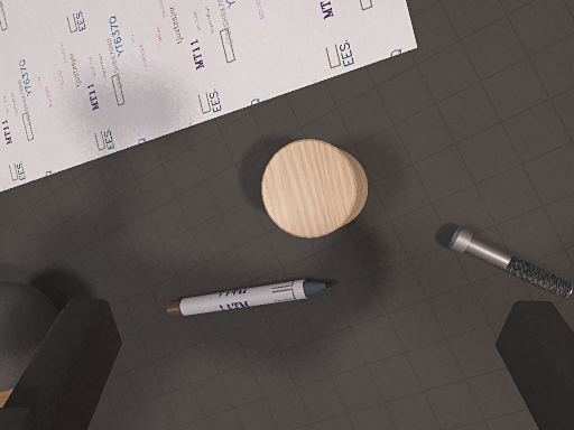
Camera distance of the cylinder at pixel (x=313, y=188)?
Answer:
174 millimeters
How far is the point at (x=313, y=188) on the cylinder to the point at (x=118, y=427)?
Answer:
219 millimeters
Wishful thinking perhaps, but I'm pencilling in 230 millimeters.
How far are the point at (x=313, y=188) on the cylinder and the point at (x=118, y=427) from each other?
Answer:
219 millimeters
